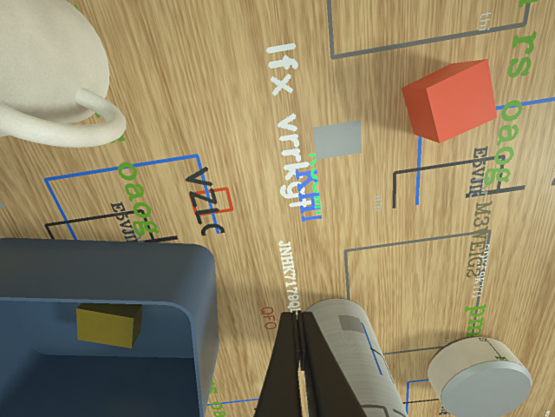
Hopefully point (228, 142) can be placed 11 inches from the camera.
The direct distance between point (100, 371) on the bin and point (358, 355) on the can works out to 9.6 inches.
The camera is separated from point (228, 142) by 8 inches.
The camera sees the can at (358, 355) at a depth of 8 inches.
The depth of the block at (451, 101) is 6.4 inches.
